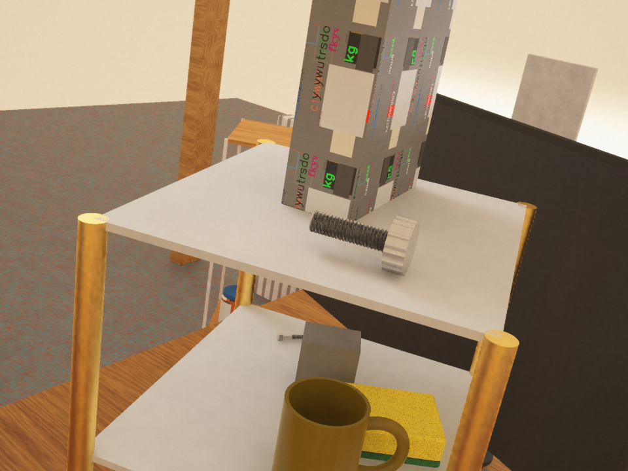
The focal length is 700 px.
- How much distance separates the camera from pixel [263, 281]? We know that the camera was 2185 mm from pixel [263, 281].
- 2185 mm.
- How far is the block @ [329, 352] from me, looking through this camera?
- Roughly 491 mm.
